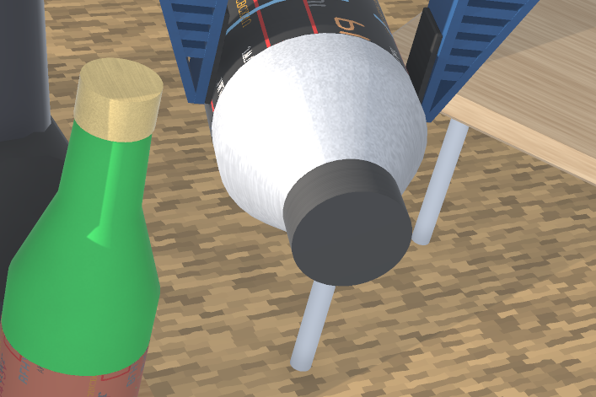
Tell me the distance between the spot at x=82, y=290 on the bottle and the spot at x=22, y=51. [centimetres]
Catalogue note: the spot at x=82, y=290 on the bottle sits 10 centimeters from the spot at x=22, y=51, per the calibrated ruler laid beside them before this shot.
10 cm
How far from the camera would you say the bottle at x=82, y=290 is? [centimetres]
approximately 55.7 cm
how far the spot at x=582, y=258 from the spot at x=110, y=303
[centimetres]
approximately 180.5 cm
